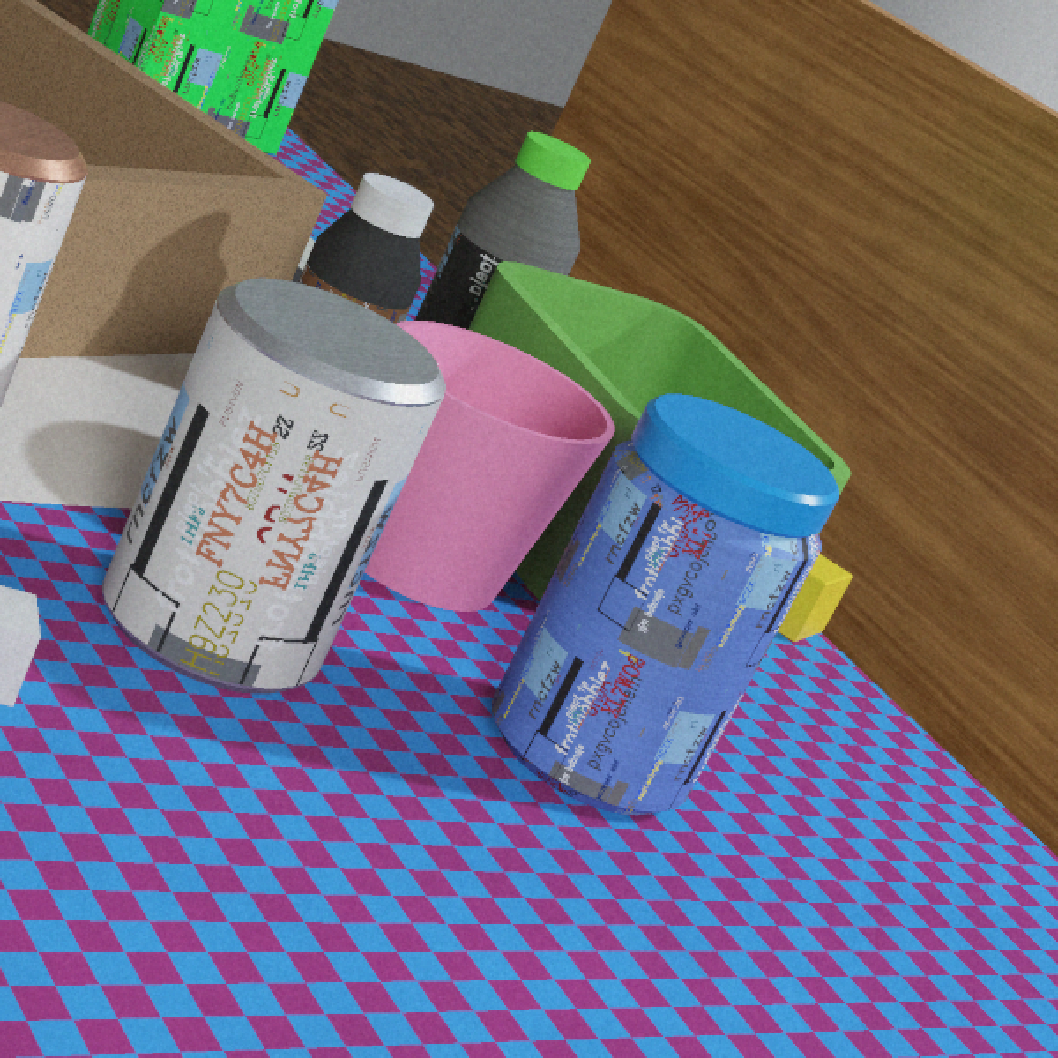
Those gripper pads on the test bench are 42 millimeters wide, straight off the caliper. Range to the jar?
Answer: 685 millimeters
